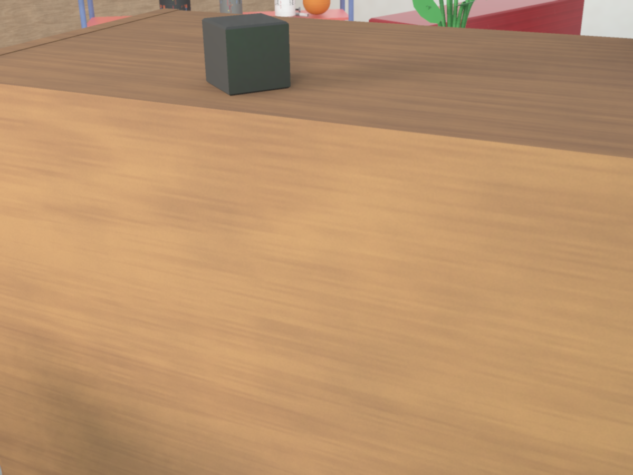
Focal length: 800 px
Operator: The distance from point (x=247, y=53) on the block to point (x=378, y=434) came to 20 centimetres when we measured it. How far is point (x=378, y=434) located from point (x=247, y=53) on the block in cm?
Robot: You said it's 20 centimetres.
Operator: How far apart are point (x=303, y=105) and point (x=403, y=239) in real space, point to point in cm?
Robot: It comes to 8 centimetres.
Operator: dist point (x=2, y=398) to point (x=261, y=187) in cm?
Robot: I get 27.3 centimetres.
